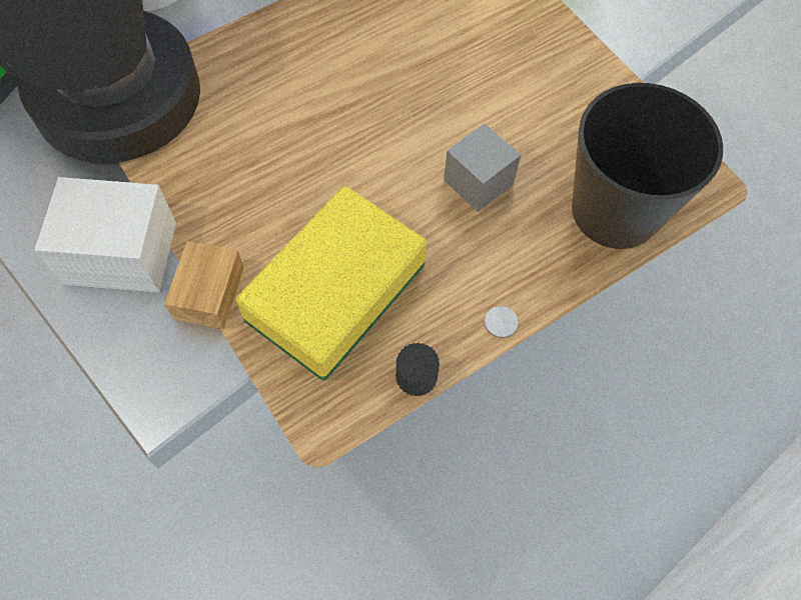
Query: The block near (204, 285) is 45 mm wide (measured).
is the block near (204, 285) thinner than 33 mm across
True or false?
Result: false
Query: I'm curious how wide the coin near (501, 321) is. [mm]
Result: 25 mm
